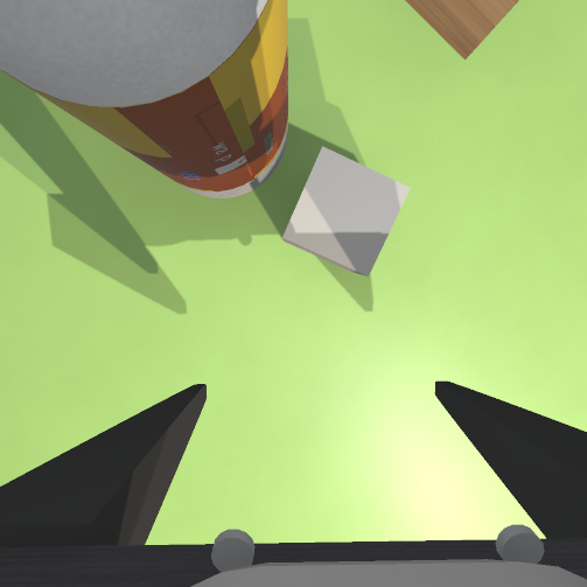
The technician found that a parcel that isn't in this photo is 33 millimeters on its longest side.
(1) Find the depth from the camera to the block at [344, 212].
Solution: 107 millimeters
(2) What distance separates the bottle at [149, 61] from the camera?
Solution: 43 millimeters
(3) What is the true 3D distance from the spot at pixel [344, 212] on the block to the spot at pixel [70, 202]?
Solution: 112 millimeters
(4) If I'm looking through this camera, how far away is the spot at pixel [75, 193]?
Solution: 135 millimeters
